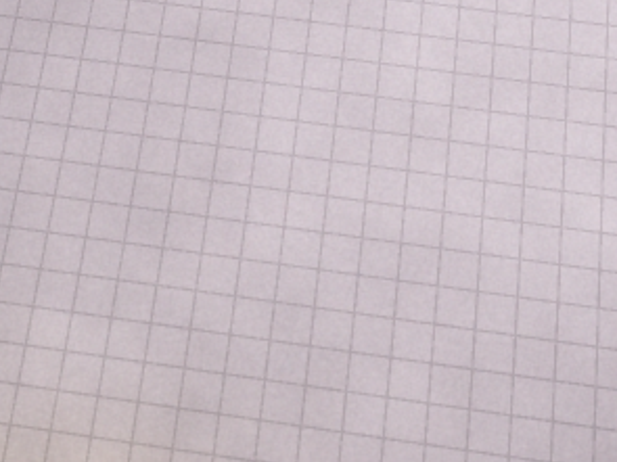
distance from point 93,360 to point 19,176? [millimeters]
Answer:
approx. 47 mm
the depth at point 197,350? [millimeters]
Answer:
approx. 172 mm
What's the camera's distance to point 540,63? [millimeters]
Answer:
approx. 208 mm
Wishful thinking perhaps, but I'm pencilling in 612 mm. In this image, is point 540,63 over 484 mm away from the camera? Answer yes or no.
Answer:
no
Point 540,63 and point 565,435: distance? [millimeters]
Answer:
approx. 89 mm
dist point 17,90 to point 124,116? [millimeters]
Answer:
approx. 27 mm
